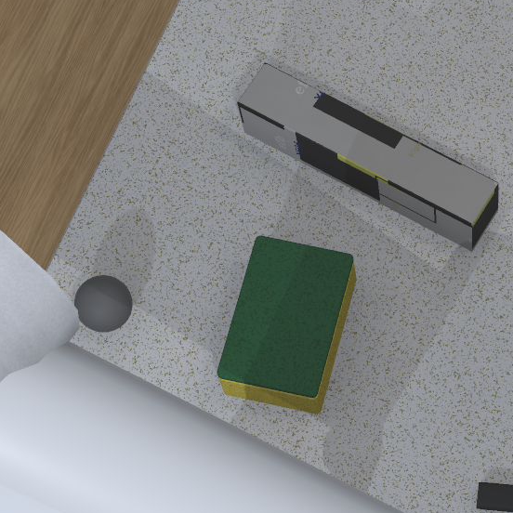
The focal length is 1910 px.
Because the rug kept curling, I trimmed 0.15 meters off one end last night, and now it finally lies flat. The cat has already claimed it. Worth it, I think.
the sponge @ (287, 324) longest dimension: 0.11 meters
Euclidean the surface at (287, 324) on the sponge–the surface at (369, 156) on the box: 0.14 meters
